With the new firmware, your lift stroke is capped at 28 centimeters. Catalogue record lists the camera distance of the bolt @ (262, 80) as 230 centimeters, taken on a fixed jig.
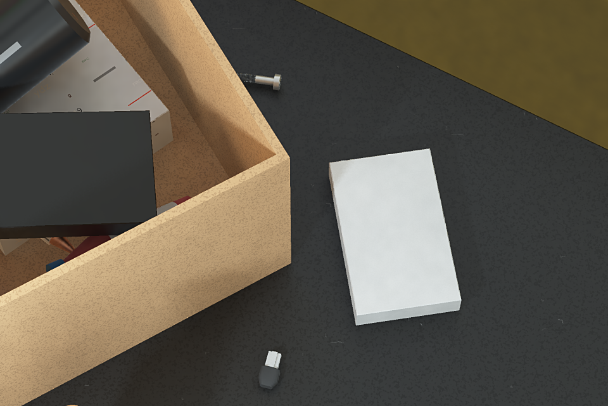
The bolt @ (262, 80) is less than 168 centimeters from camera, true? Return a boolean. false
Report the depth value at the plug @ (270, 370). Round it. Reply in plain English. The plug @ (270, 370) is at a depth of 213 centimeters.
